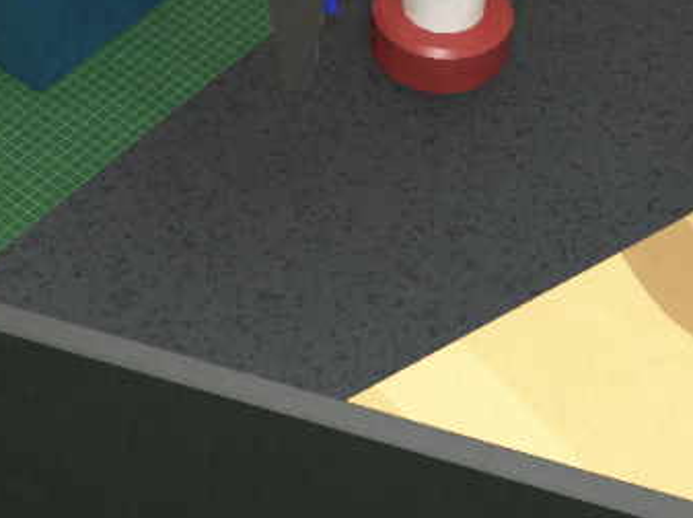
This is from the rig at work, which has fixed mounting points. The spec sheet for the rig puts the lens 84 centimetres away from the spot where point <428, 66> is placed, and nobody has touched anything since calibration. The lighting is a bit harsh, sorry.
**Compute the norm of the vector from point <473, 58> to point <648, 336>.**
16.6 centimetres

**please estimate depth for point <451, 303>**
77.2 centimetres

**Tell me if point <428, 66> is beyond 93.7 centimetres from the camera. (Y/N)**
N

